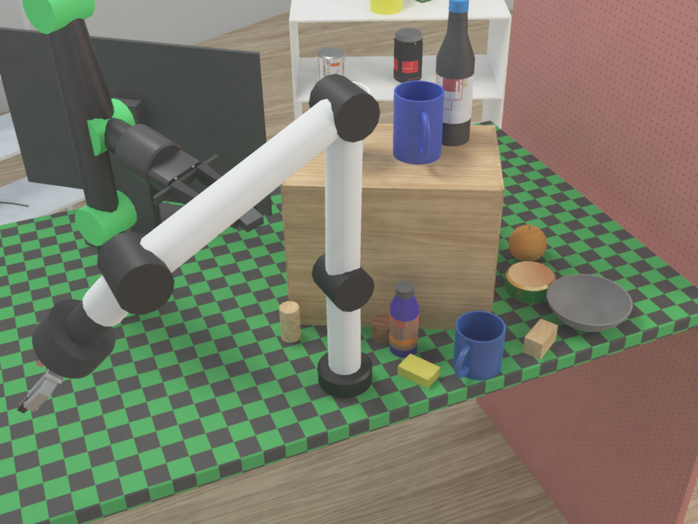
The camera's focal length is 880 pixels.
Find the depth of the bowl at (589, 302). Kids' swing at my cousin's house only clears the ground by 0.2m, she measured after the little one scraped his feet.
Approximately 1.5m.

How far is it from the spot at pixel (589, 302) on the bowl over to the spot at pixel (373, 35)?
About 3.8m, straight-line.

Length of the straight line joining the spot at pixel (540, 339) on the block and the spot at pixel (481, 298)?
0.1m or so.

